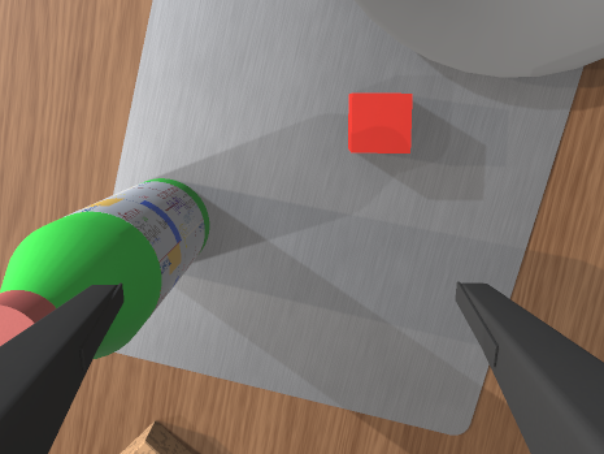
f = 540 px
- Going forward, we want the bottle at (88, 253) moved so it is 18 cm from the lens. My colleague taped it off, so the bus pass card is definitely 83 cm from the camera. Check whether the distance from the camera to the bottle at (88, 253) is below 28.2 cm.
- yep
